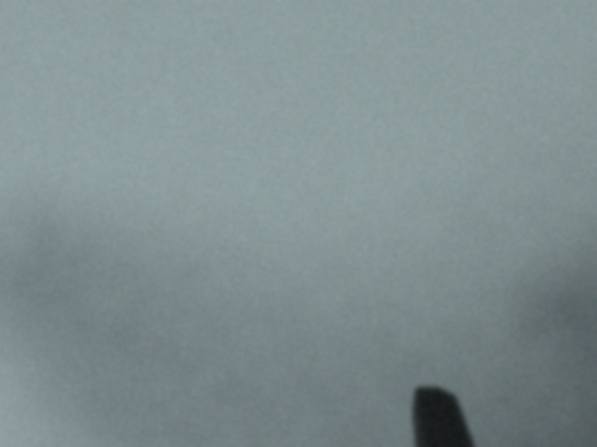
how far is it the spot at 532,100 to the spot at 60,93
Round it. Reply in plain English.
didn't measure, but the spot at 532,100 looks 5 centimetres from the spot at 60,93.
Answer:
Roughly 6 centimetres in a straight line.
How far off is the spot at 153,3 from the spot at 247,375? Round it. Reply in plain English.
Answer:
5 centimetres or so.
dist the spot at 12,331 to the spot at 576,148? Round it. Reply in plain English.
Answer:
About 8 centimetres apart.
